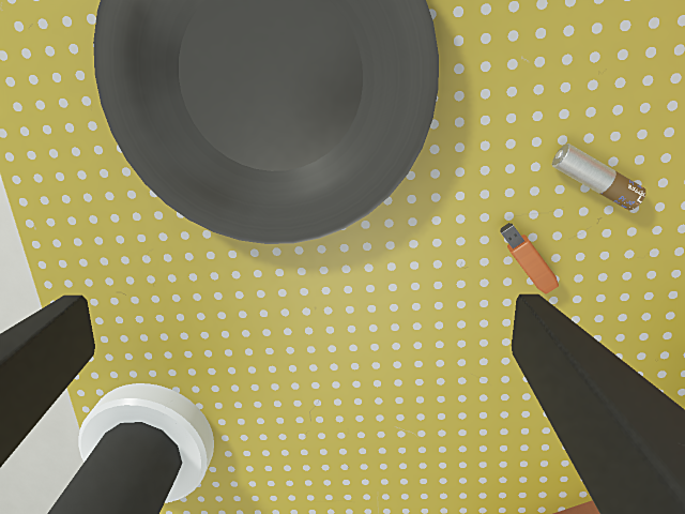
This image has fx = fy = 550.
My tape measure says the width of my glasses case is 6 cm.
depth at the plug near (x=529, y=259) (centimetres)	31.2
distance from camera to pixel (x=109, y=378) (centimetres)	37.8
